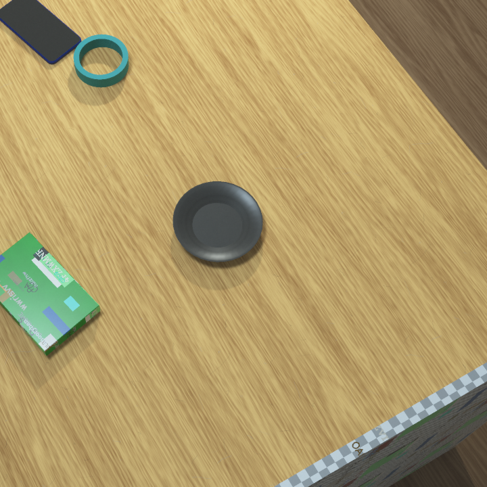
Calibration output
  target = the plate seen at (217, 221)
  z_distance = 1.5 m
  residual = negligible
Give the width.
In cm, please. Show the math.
Distance from the camera: about 150.0 cm (given)
Opposite edges: (172, 221), (262, 221)
Size in the image = 262 - 172 = 90 px
Focal length: about 920 px
Real size = distance from the camera * size in the image / focal length = 150.0 * 90 / 920 = 14.7 cm
